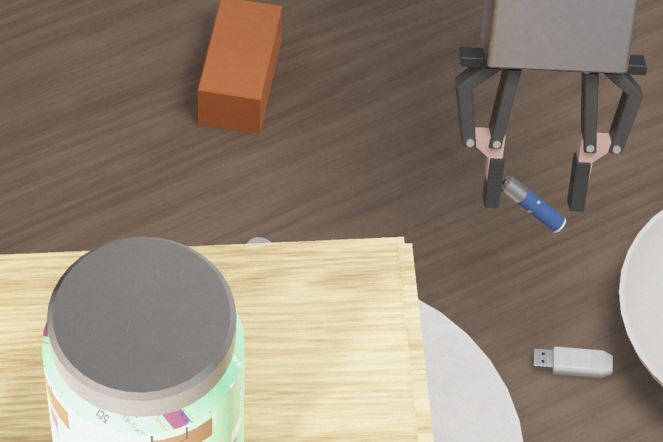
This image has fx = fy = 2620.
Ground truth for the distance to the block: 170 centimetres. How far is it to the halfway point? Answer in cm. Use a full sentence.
That comes to 85 centimeters.

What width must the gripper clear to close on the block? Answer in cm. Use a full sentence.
The span of the block from edge to edge is 4.5 centimeters.

